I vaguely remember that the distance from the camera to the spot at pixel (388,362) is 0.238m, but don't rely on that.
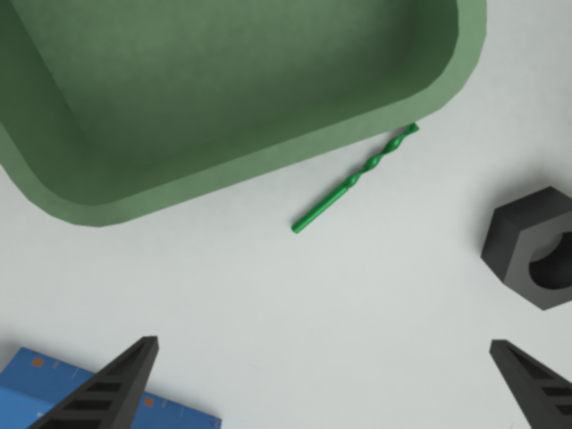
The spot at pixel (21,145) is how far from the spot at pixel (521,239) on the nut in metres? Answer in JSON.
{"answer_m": 0.163}
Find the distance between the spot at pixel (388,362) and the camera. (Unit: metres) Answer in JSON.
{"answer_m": 0.202}
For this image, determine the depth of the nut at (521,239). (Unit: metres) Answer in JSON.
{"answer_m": 0.153}
